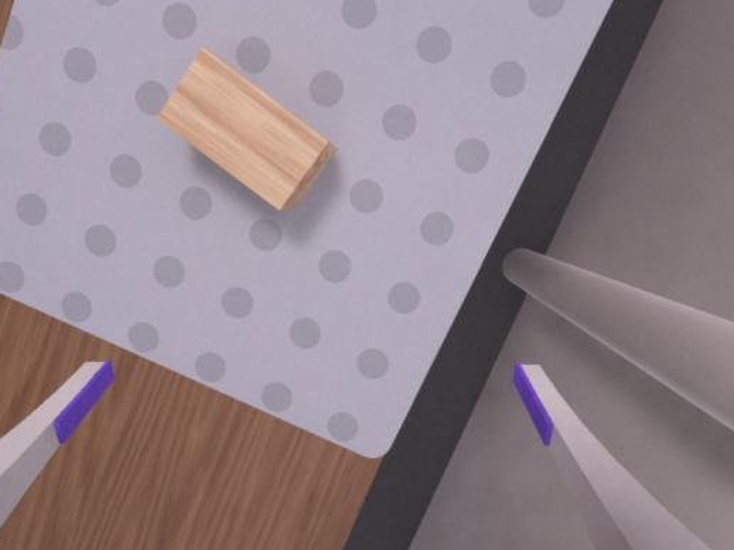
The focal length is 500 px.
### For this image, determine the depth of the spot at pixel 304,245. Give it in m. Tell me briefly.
That's 0.369 metres.

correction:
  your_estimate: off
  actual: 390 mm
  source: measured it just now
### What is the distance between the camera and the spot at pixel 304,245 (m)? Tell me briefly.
That's given as 0.39 metres.

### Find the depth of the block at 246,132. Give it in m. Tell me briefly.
0.327 metres from the camera.

